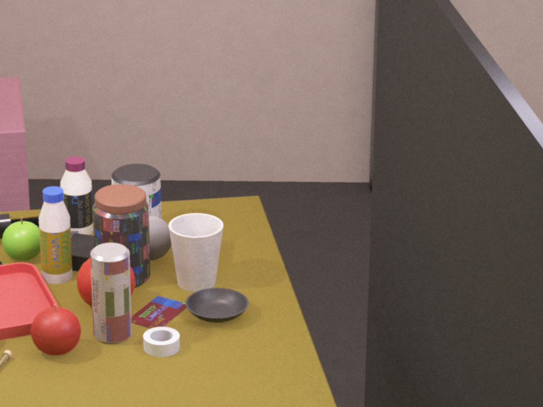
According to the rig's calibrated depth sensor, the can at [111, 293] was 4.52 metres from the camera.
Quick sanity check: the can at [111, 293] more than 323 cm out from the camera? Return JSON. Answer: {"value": true}
